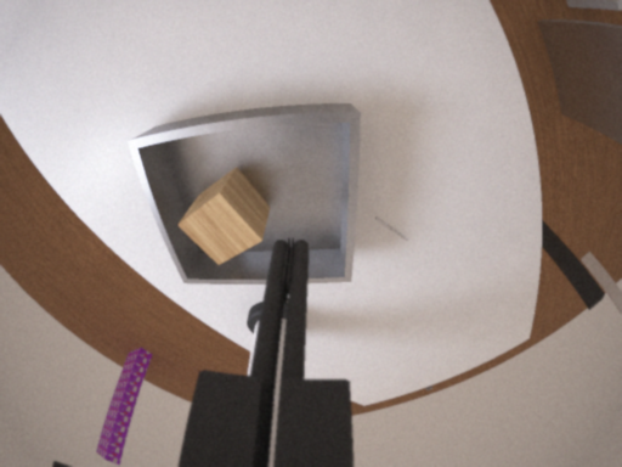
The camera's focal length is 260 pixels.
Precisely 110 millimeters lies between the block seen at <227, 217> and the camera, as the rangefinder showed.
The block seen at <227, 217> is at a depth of 110 millimeters.
